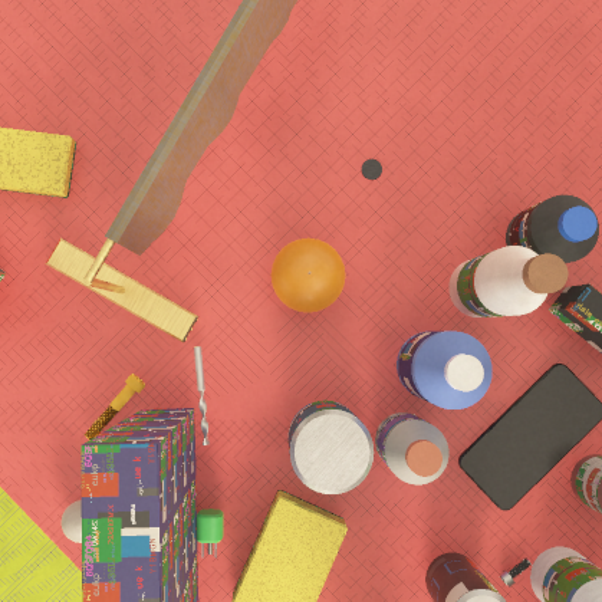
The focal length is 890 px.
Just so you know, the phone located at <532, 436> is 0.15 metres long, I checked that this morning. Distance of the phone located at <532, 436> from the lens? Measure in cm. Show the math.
Actual size = 15.0 cm (as stated)
Opposite edges: (479, 488), (584, 385)
Size in the image = sqrt((584 - 479)^2 + (488 - 385)^2) = 147 px
Depth = focal length * actual size / size in the image = 890 * 15.0 / 147 = 90.8 cm
